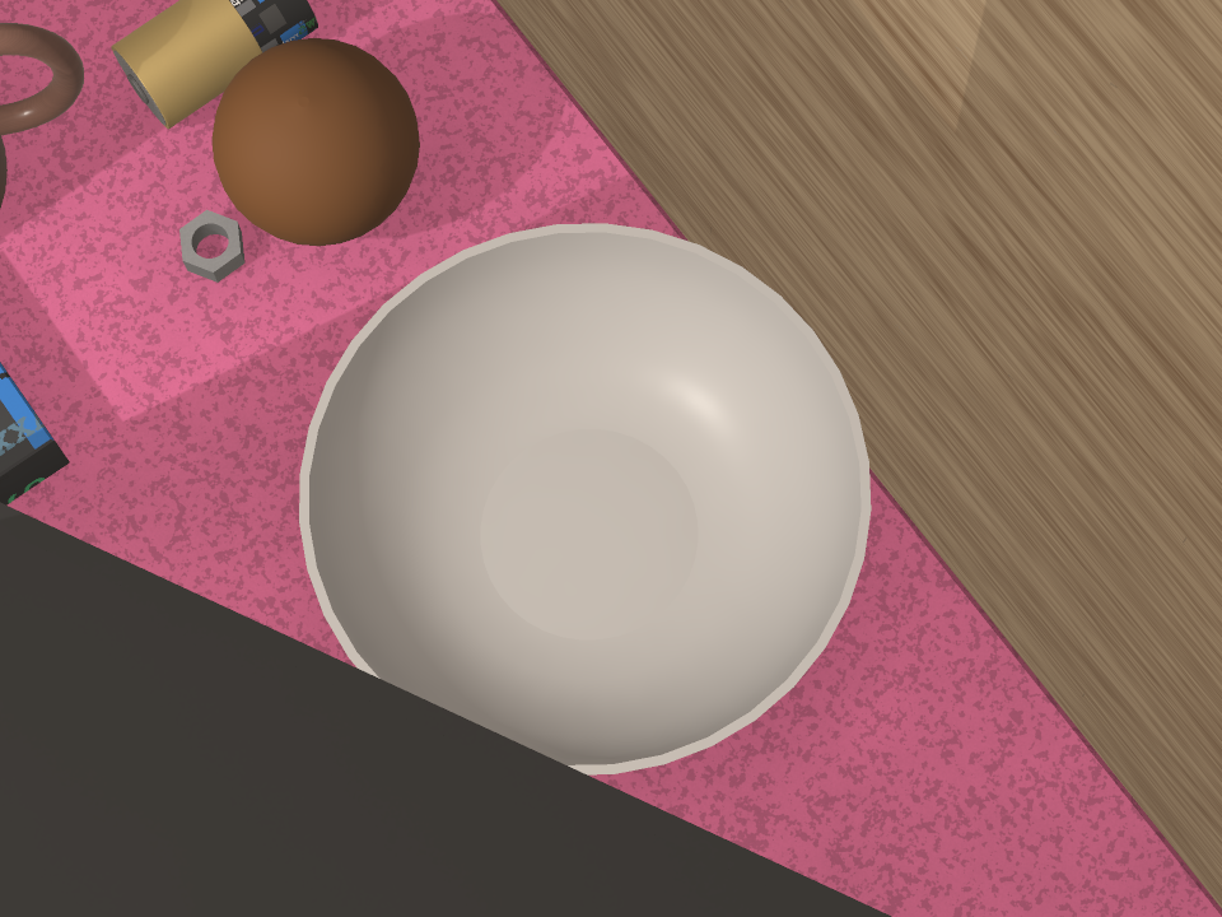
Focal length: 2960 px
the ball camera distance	92 cm
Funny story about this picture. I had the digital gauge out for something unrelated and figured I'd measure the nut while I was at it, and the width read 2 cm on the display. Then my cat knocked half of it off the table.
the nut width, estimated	2 cm
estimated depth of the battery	99 cm
